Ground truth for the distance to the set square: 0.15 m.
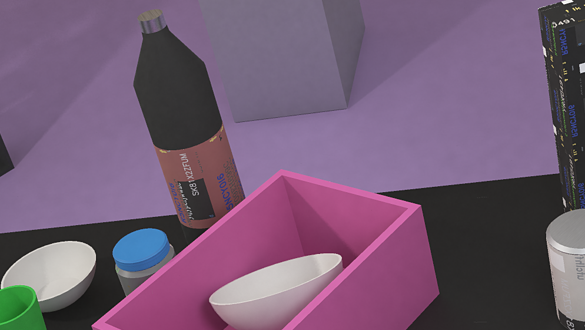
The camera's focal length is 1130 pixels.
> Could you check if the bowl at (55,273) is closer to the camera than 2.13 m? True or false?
true
